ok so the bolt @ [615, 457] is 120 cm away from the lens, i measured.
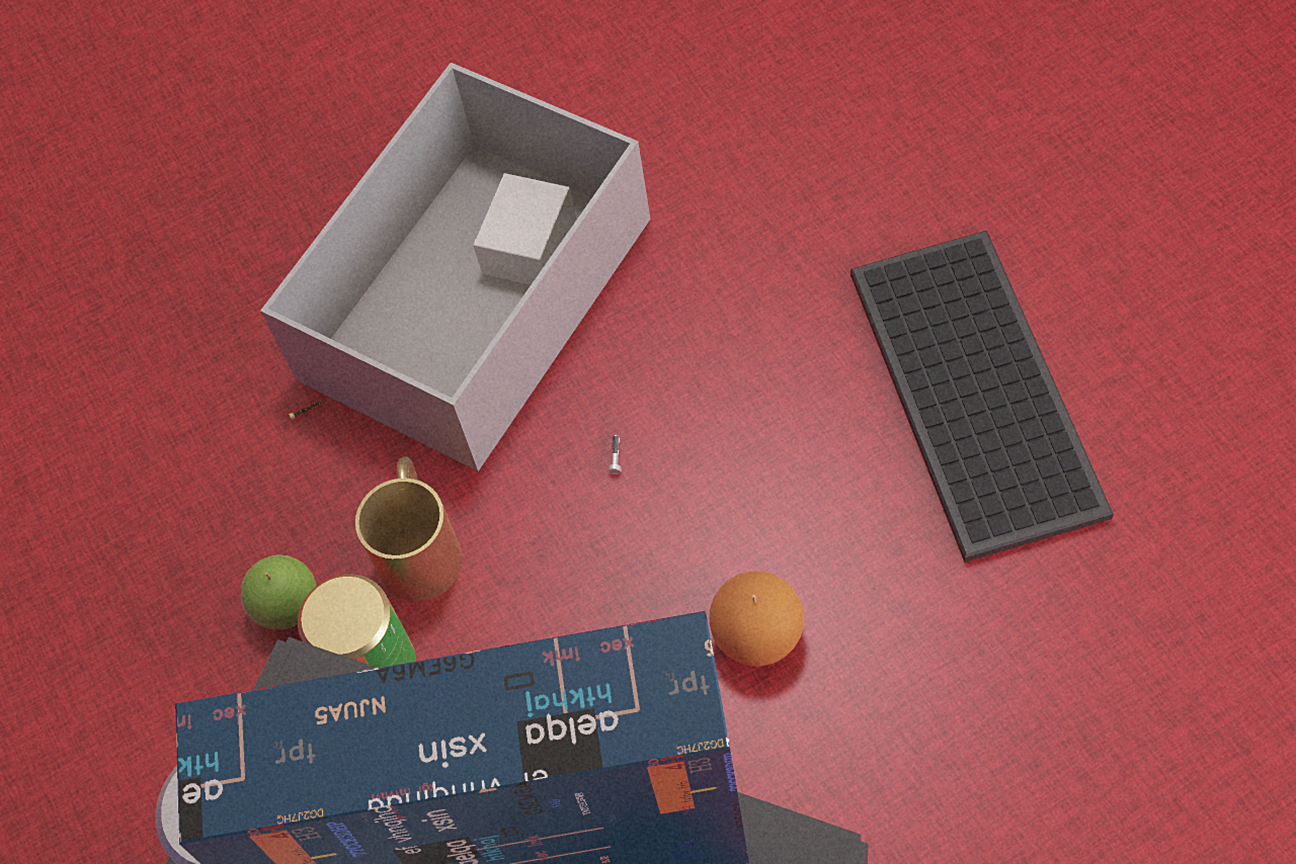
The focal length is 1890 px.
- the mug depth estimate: 119 cm.
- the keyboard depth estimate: 119 cm.
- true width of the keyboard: 9 cm.
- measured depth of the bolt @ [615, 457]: 120 cm.
